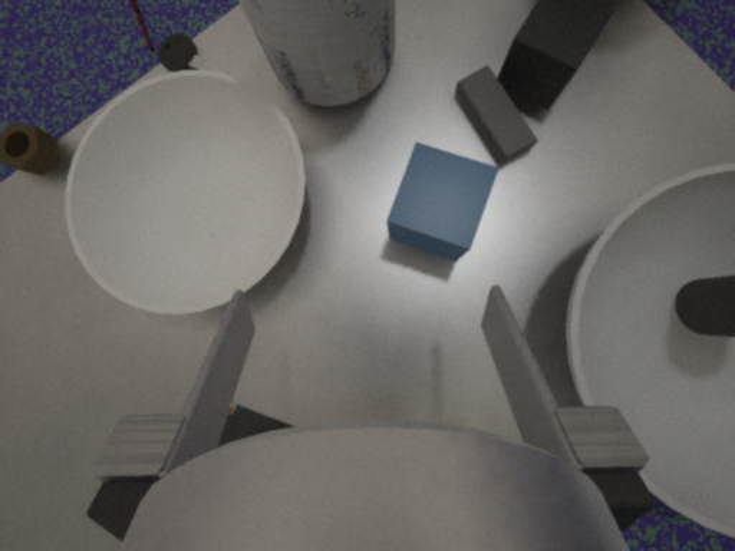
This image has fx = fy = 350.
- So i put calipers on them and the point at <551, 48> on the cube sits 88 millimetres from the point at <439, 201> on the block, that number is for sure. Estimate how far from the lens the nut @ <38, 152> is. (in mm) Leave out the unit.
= 198
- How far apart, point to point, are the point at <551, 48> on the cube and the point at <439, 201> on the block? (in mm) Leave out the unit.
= 88
